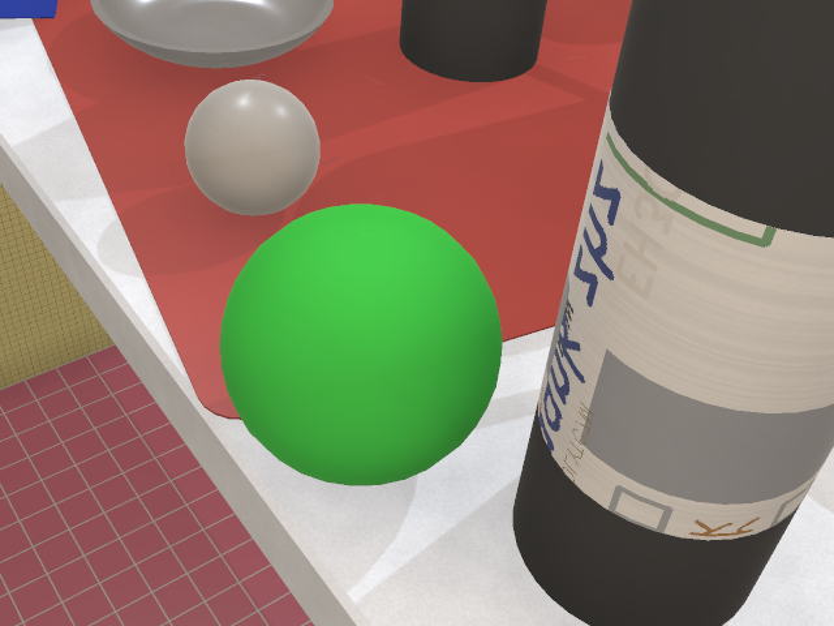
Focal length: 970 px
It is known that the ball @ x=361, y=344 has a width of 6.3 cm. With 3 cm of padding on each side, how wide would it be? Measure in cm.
12.3 cm.
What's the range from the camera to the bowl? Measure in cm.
40.4 cm.
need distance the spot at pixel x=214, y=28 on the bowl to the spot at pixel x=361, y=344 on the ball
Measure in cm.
25.2 cm.
